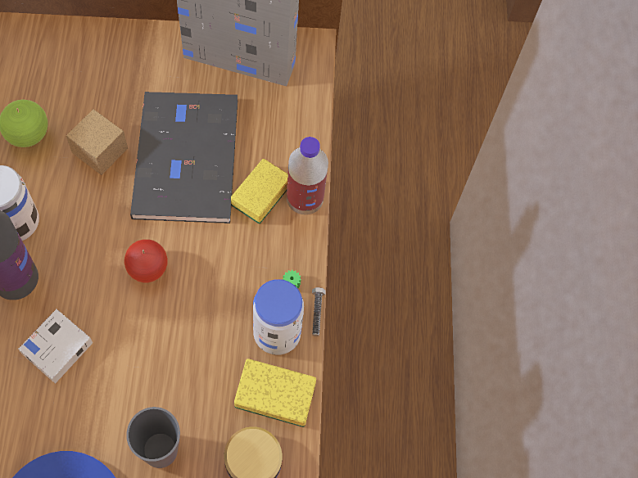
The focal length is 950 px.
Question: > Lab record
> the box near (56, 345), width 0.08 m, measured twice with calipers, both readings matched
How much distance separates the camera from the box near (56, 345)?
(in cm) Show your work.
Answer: Actual size ≈ 8.0 cm, as given
Endpoints: (36, 366), (74, 325)
Apparent size = √((74 - 36)² + (366 - 325)²) = 56 px
Distance = focal length × actual size / apparent size = 950 × 8.0 / 56 = 135.7 cm
